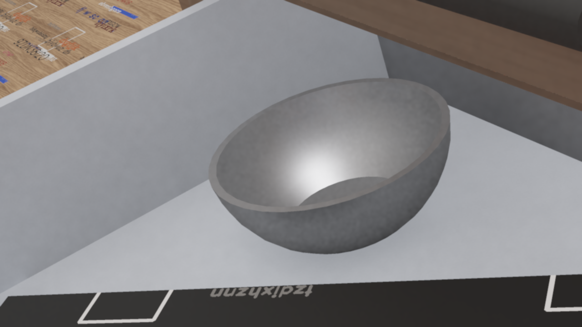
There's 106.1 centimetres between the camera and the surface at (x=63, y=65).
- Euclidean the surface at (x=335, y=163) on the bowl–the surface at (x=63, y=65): 73.4 centimetres
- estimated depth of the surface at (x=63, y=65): 106.1 centimetres
